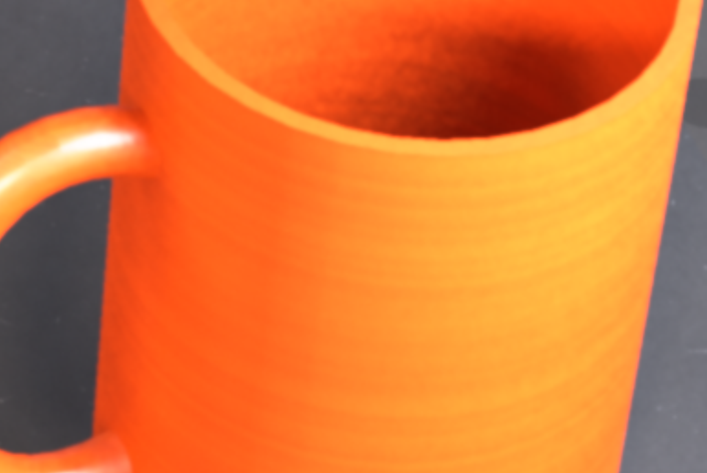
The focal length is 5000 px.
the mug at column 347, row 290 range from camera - 0.682 meters
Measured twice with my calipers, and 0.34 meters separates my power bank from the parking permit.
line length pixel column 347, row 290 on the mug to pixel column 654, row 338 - 0.134 meters
